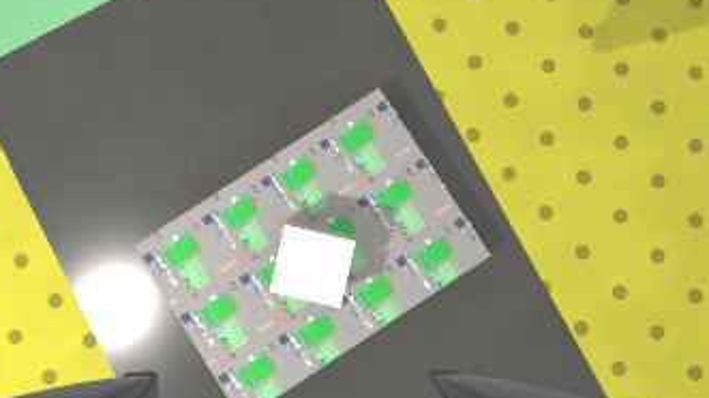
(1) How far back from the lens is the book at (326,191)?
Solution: Around 18 inches.
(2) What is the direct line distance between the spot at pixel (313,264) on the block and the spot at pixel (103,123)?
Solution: Around 8.9 inches.
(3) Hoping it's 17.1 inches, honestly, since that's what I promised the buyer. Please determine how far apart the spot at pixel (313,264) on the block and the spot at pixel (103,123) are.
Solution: Around 8.9 inches.
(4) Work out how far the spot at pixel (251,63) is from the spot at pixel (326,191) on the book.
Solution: Around 5.1 inches.
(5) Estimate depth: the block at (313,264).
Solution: Around 15.6 inches.
